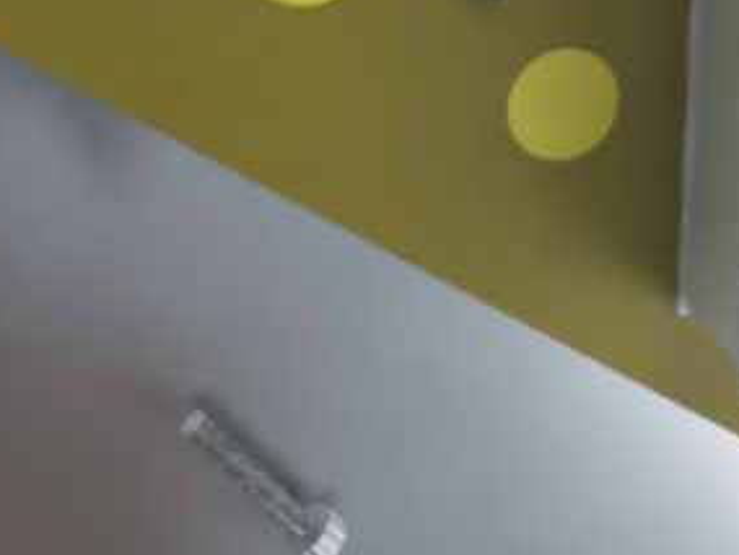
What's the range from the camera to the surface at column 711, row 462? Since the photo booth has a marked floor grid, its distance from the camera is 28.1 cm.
28.1 cm
